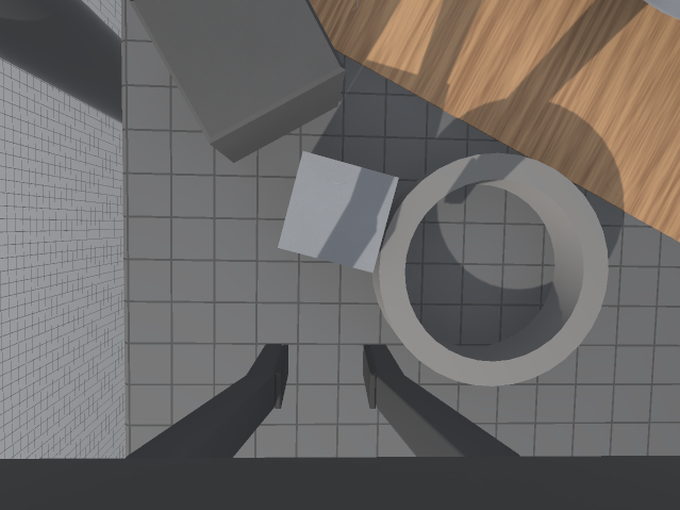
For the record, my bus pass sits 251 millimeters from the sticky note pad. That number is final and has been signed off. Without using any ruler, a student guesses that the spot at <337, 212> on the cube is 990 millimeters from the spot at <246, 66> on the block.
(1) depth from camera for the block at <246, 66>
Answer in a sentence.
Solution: The distance from the camera to the block at <246, 66> is 158 millimeters.
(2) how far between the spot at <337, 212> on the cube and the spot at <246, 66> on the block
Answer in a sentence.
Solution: The direct distance between the spot at <337, 212> on the cube and the spot at <246, 66> on the block works out to 59 millimeters.
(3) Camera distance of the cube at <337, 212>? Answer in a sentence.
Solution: The camera is separated from the cube at <337, 212> by 179 millimeters.
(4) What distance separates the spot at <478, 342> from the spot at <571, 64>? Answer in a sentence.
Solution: The direct distance between the spot at <478, 342> and the spot at <571, 64> works out to 135 millimeters.
